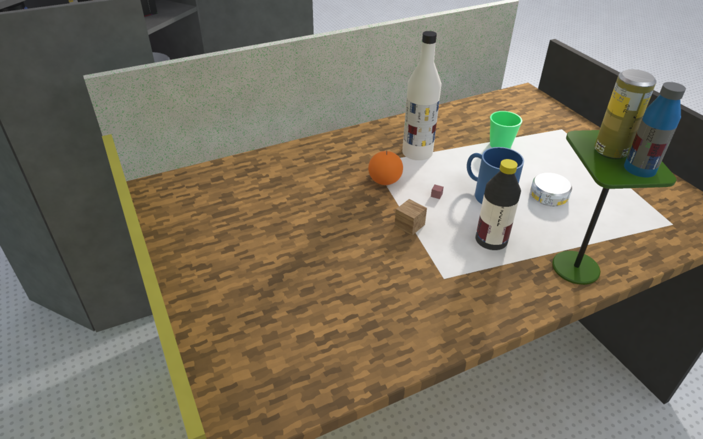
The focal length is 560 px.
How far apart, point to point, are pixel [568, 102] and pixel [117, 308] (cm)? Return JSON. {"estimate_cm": 153.7}
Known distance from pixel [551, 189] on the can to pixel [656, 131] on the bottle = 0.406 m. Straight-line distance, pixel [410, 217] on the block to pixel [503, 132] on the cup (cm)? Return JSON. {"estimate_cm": 39.8}
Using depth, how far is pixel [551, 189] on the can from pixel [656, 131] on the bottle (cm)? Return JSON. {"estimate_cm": 40.6}
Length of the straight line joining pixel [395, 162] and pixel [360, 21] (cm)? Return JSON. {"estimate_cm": 298.1}
